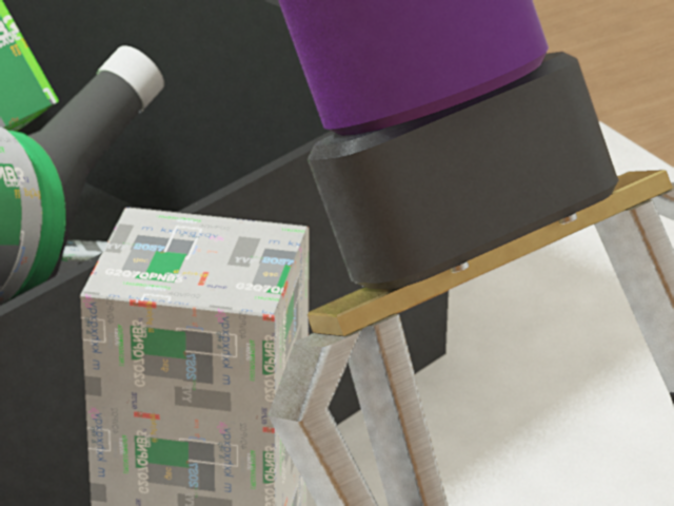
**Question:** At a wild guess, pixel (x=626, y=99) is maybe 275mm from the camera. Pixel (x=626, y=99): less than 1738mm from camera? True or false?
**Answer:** false

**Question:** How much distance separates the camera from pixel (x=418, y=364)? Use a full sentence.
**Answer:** The range from the camera to pixel (x=418, y=364) is 1241mm.

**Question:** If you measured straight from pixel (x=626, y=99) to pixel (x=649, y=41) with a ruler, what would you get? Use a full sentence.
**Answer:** Measured point to point, pixel (x=626, y=99) and pixel (x=649, y=41) are 192mm apart.

